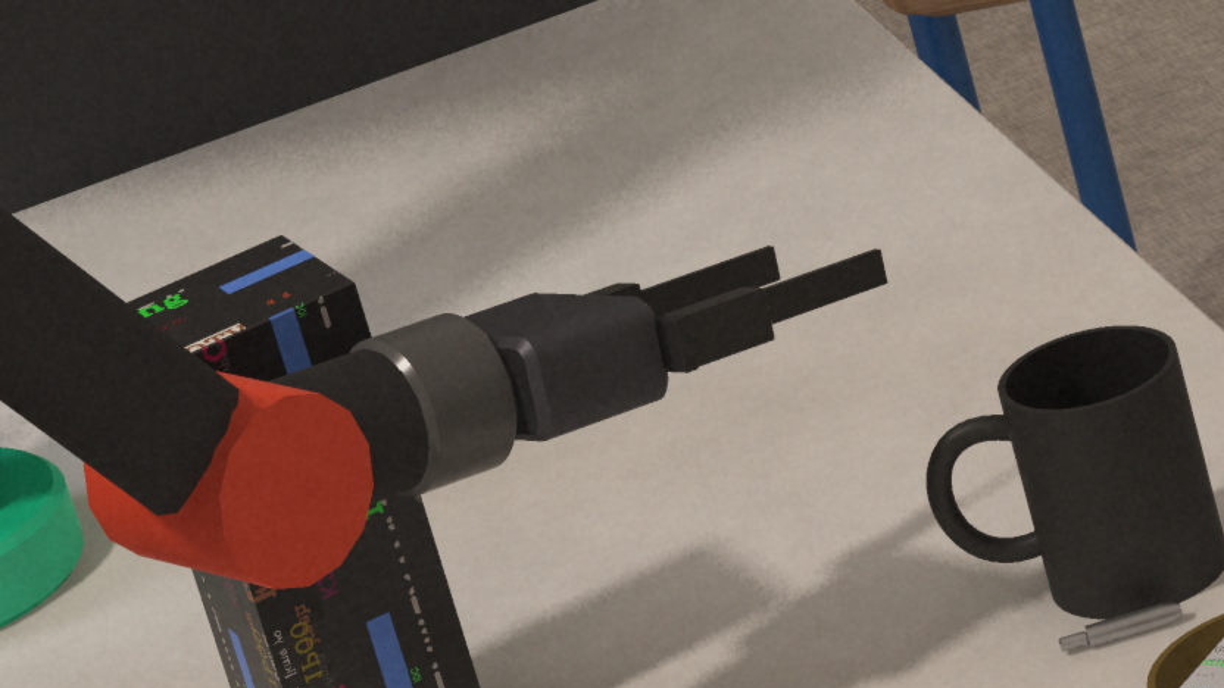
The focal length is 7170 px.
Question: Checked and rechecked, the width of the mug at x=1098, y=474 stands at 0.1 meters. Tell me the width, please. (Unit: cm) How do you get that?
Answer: Physical size ≈ 10.0 cm (as stated)
So the width is 10.0 cm.
